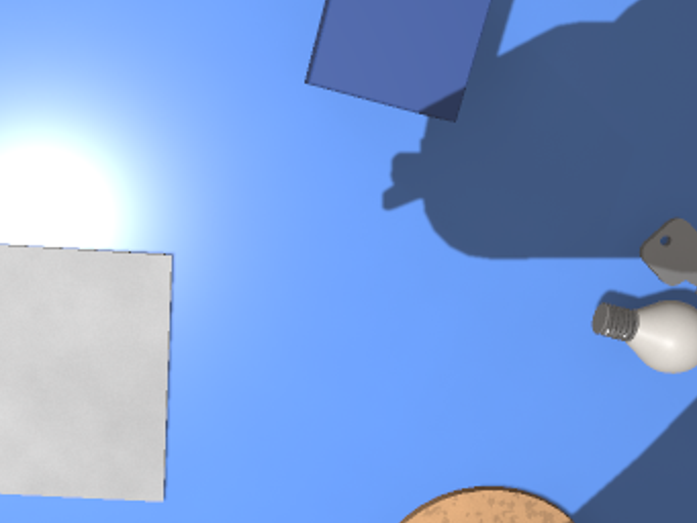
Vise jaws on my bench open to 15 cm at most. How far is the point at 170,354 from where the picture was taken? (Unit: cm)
32 cm
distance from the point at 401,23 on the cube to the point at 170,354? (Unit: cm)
15 cm
